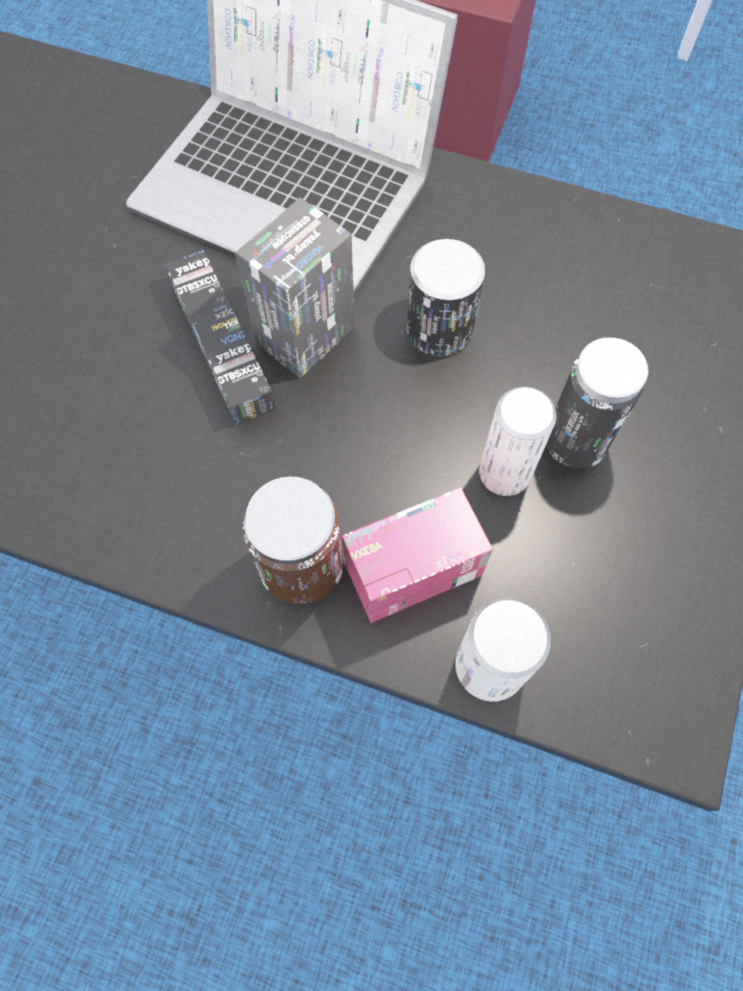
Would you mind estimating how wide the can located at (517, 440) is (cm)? 4.9 cm
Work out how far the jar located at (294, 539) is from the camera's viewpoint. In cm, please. 68.1 cm
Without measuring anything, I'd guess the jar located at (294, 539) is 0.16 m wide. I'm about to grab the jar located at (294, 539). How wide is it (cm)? 8 cm
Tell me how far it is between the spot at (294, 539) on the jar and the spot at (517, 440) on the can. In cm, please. 21.4 cm
